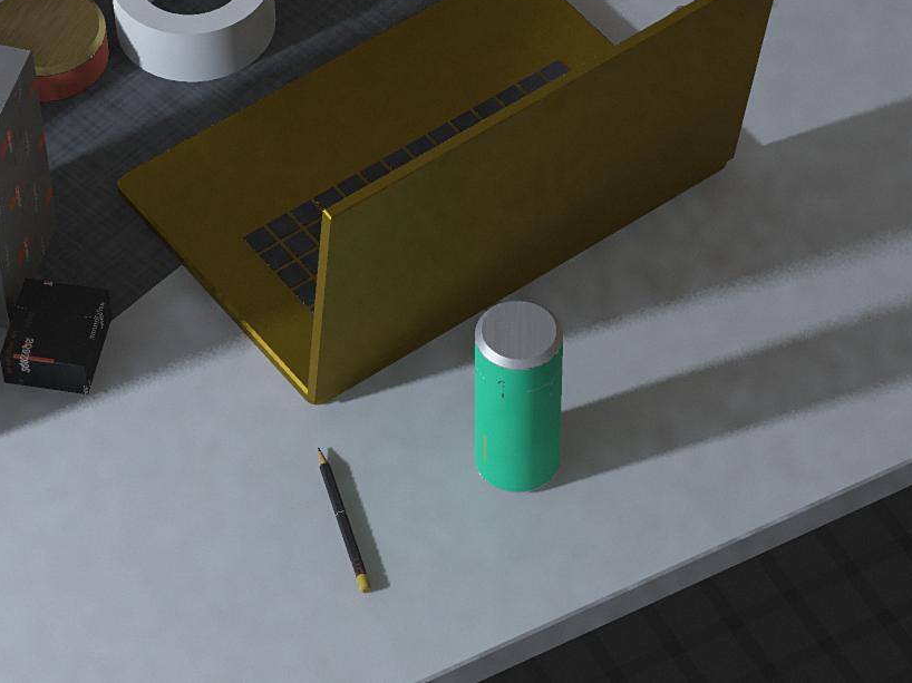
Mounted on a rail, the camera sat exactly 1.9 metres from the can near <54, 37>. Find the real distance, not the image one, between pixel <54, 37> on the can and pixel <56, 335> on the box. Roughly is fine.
0.2 metres

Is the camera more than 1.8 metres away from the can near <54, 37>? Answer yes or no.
yes

